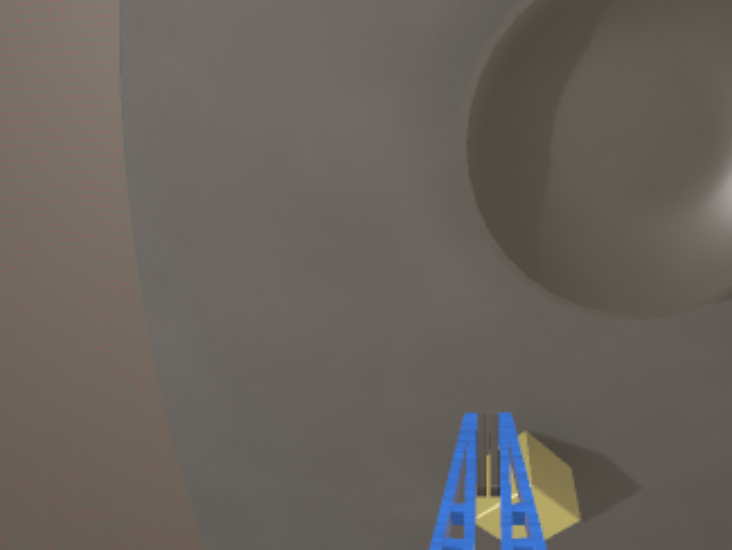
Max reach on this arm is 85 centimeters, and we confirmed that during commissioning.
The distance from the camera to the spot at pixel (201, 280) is 29.4 centimeters.
